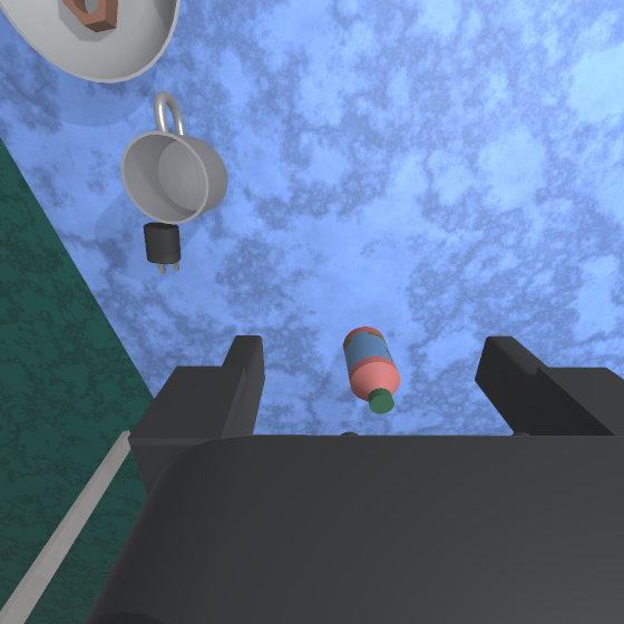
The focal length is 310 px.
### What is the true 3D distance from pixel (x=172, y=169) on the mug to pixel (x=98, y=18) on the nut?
0.14 m.

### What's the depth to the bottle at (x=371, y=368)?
0.395 m.

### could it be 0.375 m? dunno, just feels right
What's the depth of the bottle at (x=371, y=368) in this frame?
0.395 m.

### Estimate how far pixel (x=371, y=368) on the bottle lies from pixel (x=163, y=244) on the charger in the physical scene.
0.306 m.

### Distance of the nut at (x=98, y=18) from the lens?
0.299 m.

